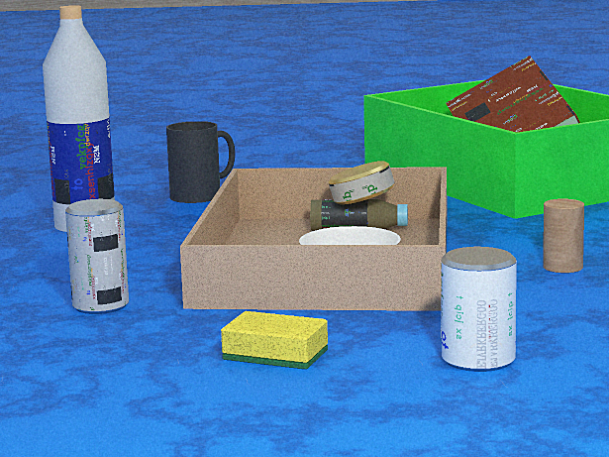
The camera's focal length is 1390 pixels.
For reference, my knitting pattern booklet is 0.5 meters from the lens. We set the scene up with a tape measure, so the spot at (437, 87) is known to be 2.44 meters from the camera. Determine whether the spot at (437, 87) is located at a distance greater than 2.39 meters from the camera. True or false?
True

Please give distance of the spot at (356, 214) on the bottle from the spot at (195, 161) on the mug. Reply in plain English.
I get 0.34 meters.

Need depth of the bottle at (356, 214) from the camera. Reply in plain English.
It's 1.98 meters away.

